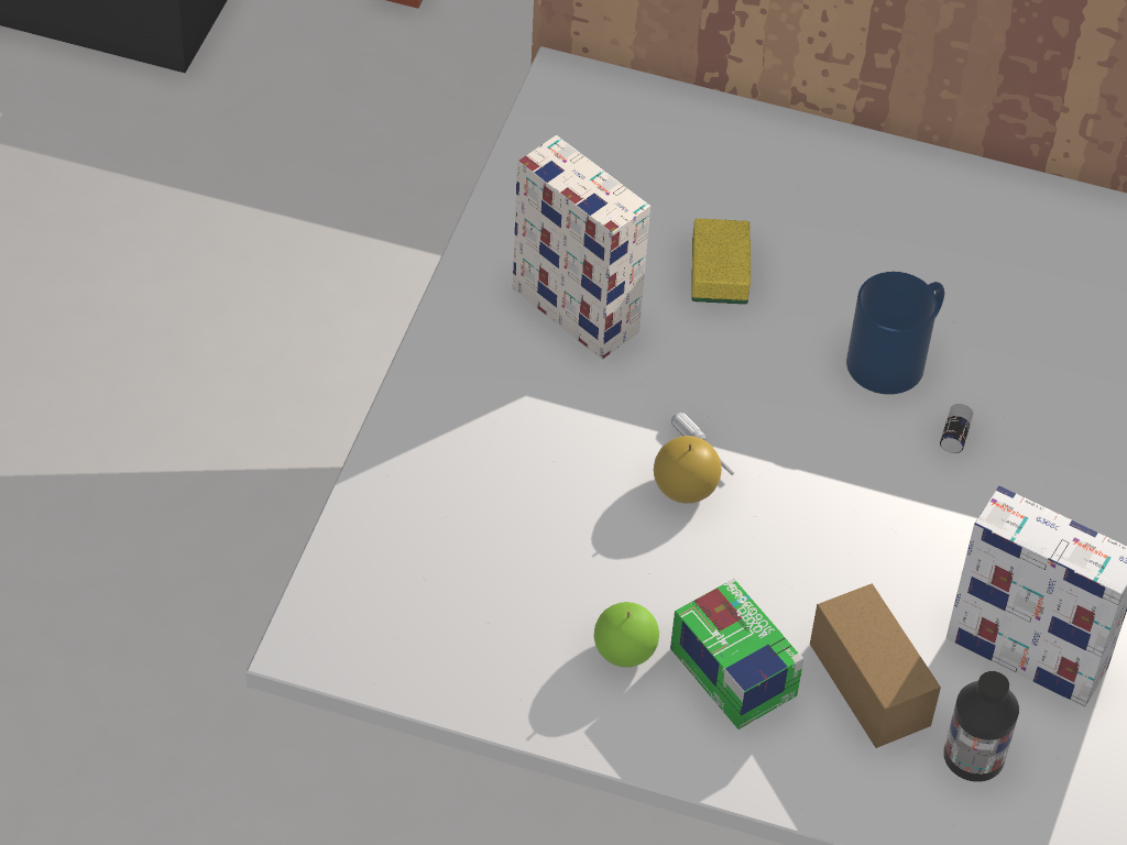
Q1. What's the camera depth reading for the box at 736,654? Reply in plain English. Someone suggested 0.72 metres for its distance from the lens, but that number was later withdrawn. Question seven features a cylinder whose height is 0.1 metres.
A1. Relative to the camera, the box at 736,654 sits at a depth of 2.88 metres.

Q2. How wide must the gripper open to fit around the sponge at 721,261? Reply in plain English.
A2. The true width of the sponge at 721,261 is 0.06 metres.

